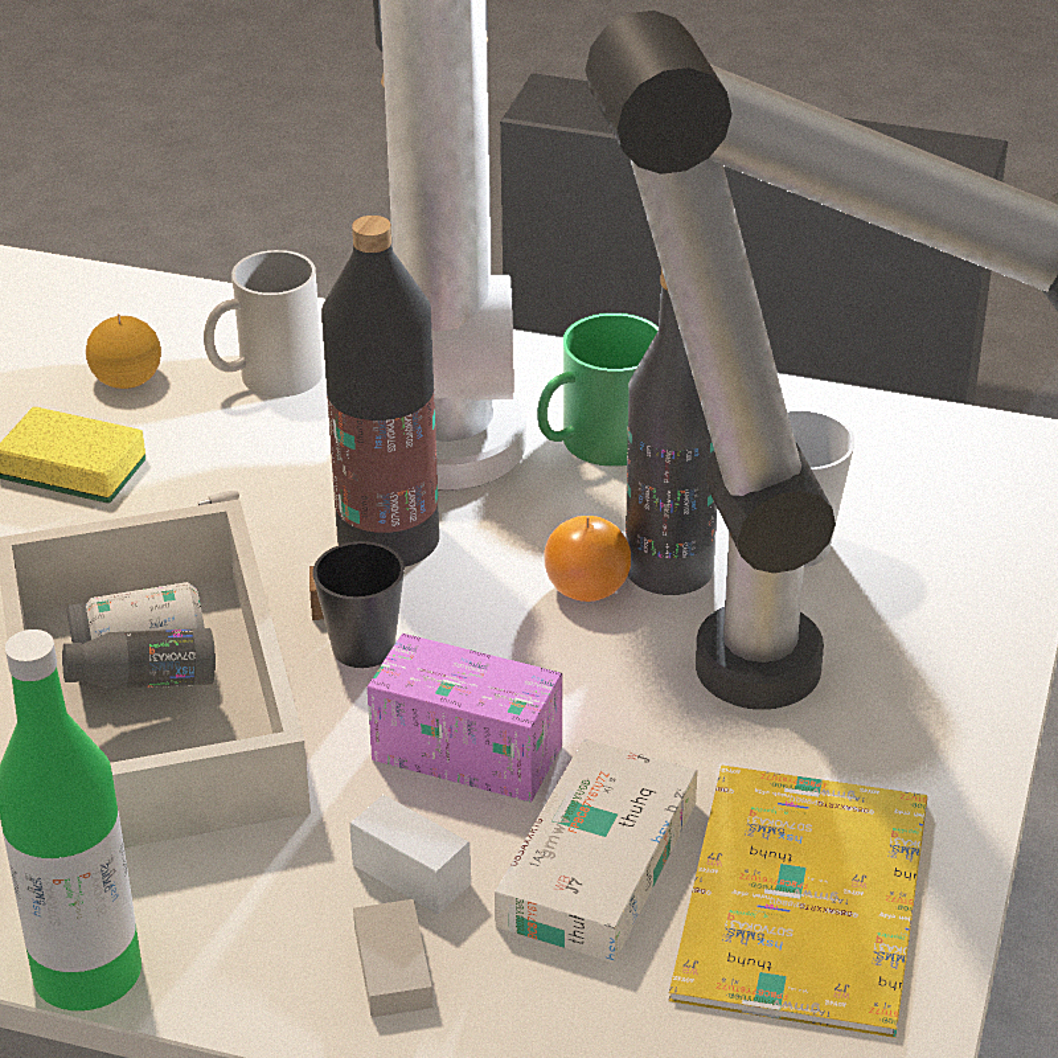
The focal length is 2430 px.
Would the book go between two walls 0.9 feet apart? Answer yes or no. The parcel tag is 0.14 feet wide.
yes
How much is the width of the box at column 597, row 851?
0.3 feet
